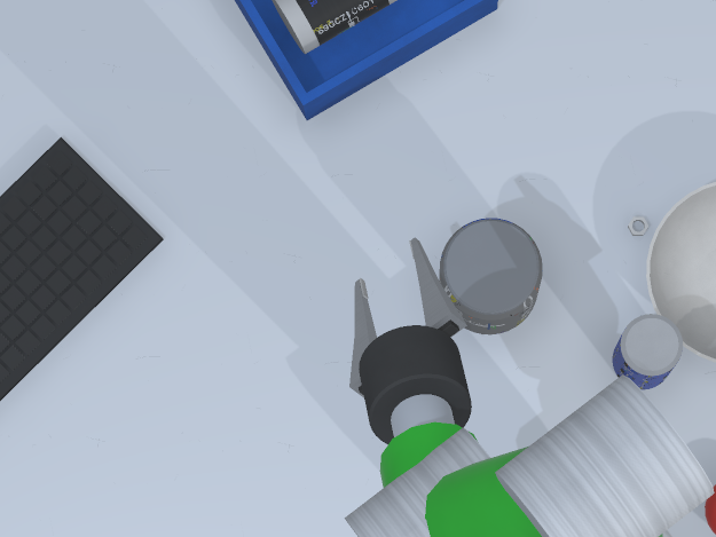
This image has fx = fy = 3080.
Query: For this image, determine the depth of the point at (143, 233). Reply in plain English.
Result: Depth: 2.75 m.
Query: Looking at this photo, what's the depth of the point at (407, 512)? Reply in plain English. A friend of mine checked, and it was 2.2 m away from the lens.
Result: The stated value is 2.2 m.
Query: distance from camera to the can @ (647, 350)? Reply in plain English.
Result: 2.65 m from the camera.
